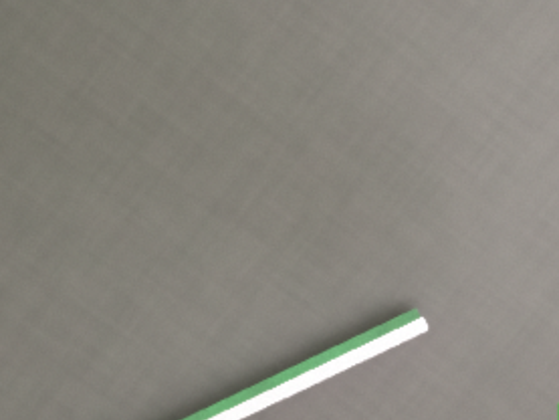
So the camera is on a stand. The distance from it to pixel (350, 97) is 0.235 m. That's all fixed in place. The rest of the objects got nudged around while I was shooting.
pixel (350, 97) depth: 0.235 m
